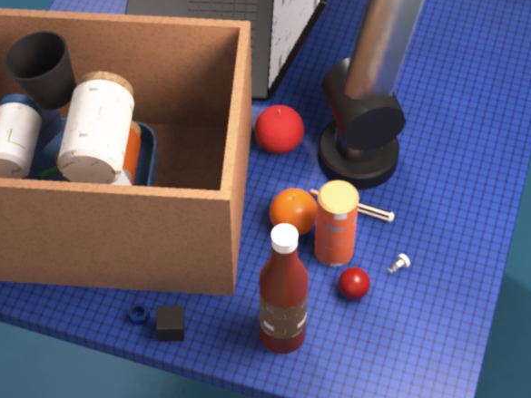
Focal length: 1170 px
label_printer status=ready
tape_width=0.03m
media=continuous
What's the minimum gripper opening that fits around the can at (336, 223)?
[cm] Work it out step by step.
Depth ≈ 152.5 cm
Endpoints: (316, 222), (355, 224)
Size in the image = √((355 - 316)² + (224 - 222)²) = 39 px
Actual size = depth · size in the image / focal length = 152.5 · 39 / 1170 = 5.1 cm
